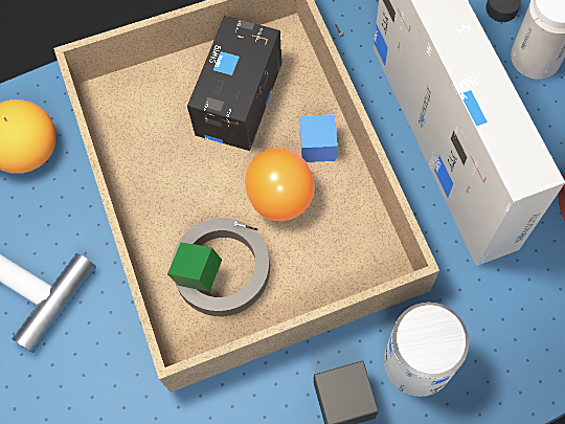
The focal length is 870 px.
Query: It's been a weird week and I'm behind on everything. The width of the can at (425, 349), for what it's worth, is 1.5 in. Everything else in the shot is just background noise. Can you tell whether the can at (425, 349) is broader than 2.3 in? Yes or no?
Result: no
